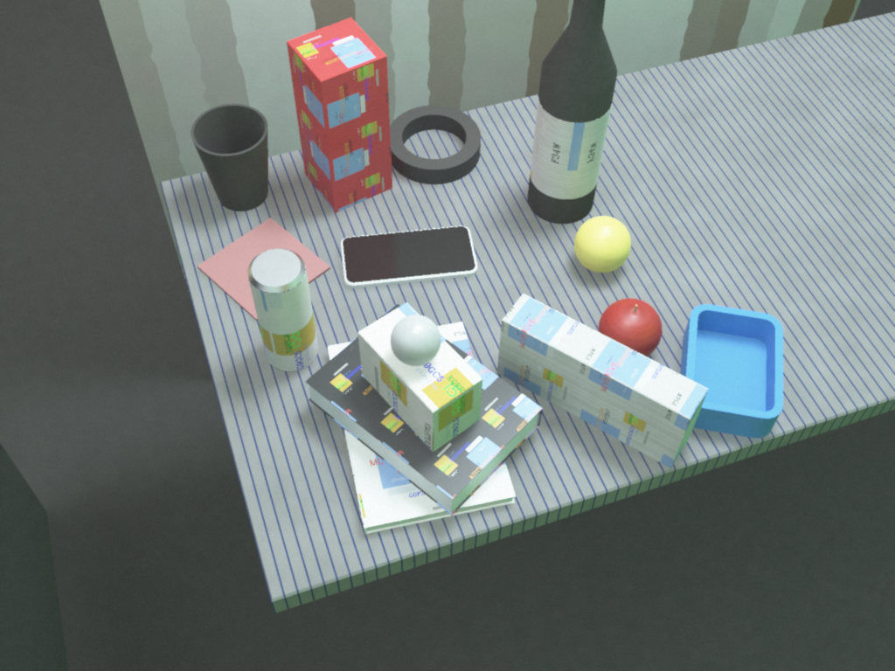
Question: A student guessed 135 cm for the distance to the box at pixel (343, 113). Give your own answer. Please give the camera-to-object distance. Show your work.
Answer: Actual size ≈ 20.1 cm
Edges: (333, 24), (358, 203)
Apparent size = sqrt((358 - 333)^2 + (203 - 24)^2) = 181 px
Focal length ≈ 1010 px
Depth = focal length * actual size / apparent size = 1010 * 20.1 / 181 = 112.2 cm
